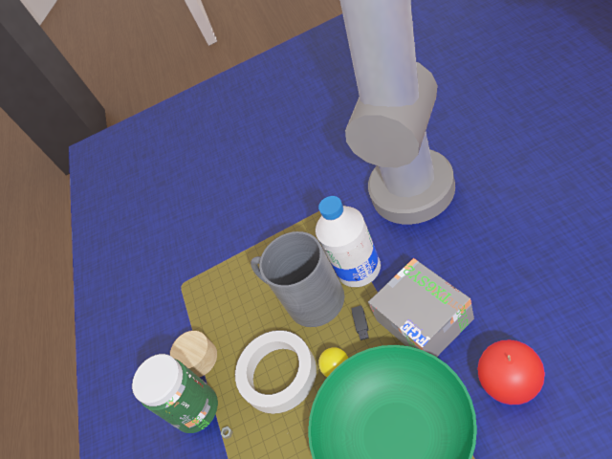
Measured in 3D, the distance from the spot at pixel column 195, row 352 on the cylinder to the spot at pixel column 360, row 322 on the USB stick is 0.238 metres.
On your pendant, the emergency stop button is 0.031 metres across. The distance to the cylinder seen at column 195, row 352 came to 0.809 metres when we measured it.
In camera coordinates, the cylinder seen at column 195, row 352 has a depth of 0.809 metres.
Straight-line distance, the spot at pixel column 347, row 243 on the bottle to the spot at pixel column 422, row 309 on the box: 0.127 metres.
